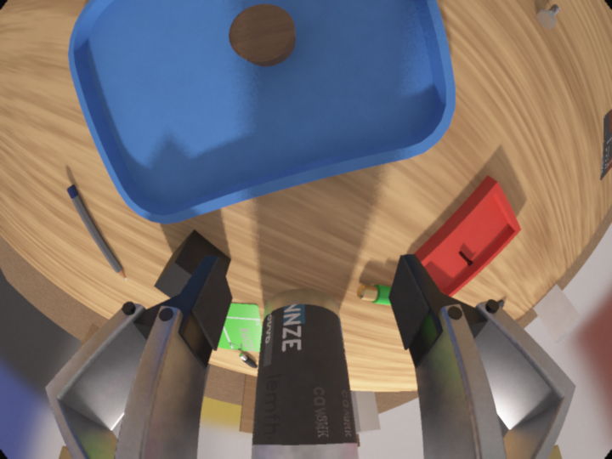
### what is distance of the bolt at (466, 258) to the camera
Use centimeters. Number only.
15.2

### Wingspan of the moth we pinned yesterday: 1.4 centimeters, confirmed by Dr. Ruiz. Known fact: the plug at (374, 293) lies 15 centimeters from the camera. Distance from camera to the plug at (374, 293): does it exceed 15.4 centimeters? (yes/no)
No.

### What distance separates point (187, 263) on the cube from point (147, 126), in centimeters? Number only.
7.5

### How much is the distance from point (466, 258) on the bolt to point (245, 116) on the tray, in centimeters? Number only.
16.8

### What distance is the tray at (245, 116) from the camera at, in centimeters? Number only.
9.5

